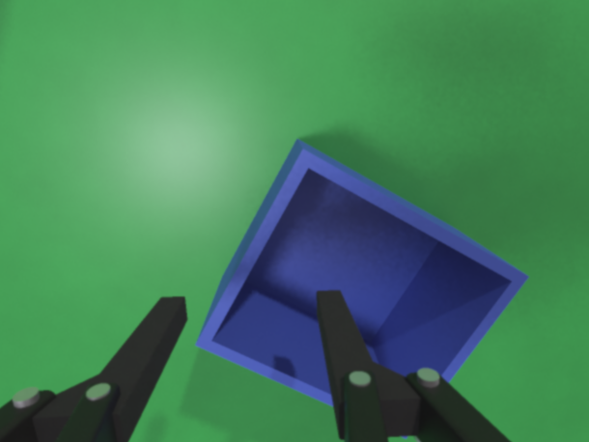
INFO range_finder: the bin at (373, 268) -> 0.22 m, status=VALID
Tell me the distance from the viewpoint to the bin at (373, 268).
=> You said it's 0.22 m.
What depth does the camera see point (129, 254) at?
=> It's 0.217 m away.
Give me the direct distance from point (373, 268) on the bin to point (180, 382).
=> It comes to 0.14 m.
